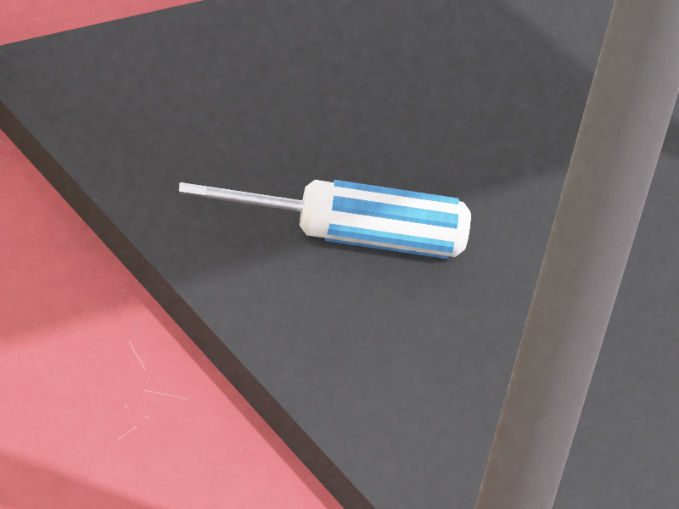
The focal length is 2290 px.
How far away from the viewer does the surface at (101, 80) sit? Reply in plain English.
91.4 cm or so.
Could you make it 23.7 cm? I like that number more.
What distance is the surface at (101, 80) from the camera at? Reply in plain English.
Depth: 91.4 cm.
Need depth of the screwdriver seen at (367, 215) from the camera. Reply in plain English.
That's 84.1 cm.
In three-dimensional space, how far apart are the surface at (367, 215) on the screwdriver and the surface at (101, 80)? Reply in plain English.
Just about 14 cm.
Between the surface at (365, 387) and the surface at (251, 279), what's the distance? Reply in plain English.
Around 6.6 cm, point to point.
